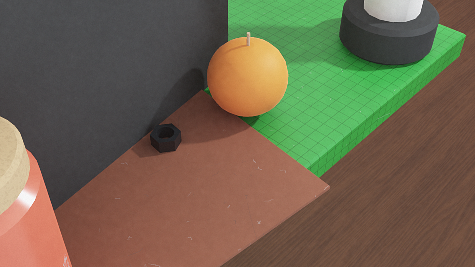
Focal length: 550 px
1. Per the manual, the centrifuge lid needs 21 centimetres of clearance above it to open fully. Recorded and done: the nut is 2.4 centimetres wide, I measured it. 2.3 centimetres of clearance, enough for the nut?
No.
